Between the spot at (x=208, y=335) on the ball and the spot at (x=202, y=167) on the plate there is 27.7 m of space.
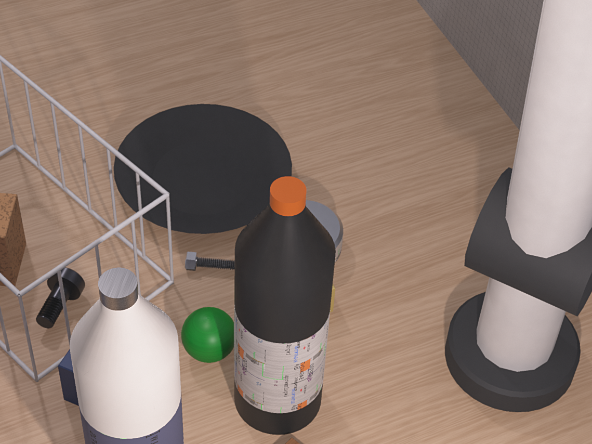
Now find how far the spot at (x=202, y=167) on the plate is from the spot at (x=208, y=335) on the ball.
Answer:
I think there's been a mix-up: it looks like 27.7 centimeters, not 27.7 m.
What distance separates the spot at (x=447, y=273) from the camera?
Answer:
140.1 centimeters
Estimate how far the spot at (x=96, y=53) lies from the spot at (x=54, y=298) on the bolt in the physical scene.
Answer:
40.9 centimeters
